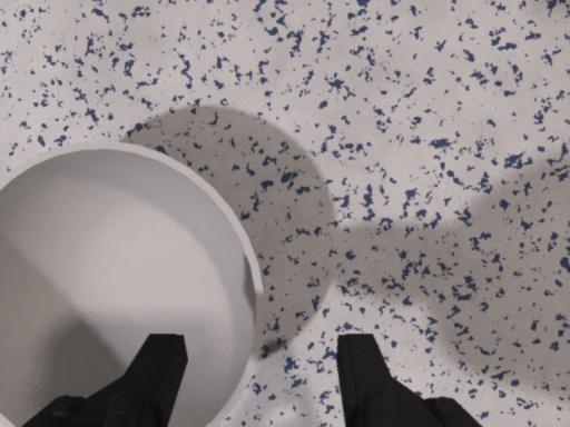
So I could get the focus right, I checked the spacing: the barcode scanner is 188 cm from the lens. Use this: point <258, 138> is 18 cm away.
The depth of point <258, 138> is 18 cm.
